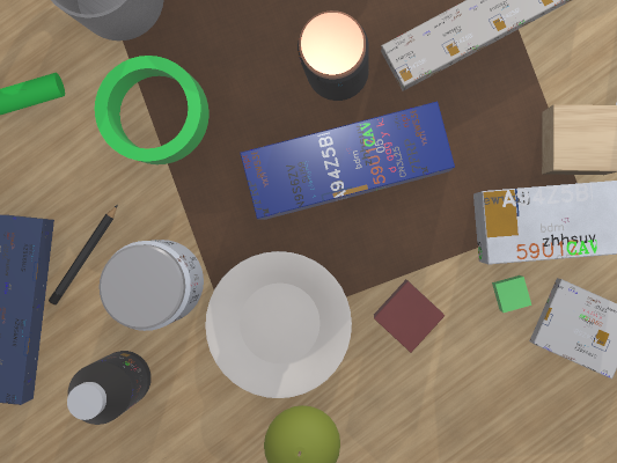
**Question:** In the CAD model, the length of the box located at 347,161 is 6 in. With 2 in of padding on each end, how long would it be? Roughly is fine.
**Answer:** 10 in

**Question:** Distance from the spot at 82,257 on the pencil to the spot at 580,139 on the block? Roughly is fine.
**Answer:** 16 in

